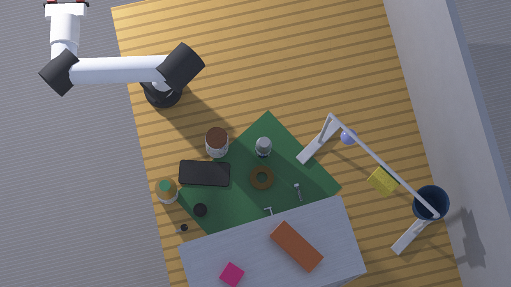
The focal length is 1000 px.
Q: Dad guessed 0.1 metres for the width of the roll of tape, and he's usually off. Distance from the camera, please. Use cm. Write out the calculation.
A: Actual size ≈ 6.7 cm
Edges: (249, 177), (273, 177)
Apparent size = 273 - 249 = 24 px
Distance from the camera = focal length * actual size / apparent size = 1000 * 6.7 / 24 = 279.2 cm
